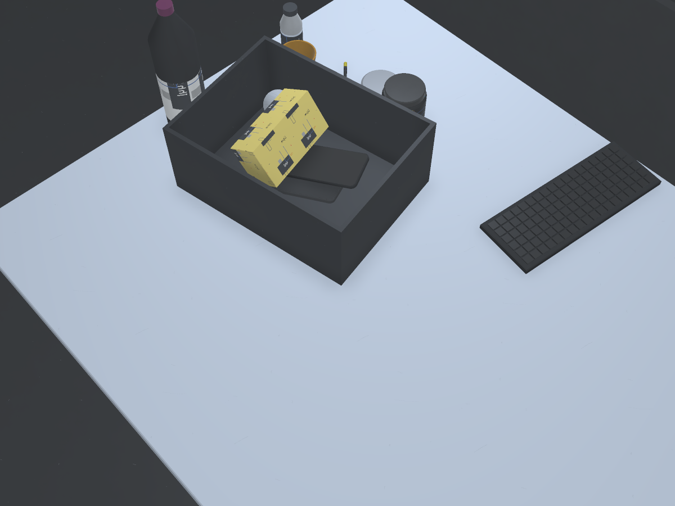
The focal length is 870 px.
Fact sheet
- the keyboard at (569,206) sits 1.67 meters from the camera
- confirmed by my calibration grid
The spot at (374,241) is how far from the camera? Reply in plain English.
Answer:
Measured from the camera, the spot at (374,241) is 1.63 meters away.
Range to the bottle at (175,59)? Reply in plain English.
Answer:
The depth of the bottle at (175,59) is 1.61 meters.
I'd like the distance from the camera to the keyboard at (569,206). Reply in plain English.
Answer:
The keyboard at (569,206) sits 1.67 meters from the camera.
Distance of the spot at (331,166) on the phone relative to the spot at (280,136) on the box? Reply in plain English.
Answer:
Taking depth into account, the spot at (280,136) on the box and the spot at (331,166) on the phone are 0.11 meters apart.
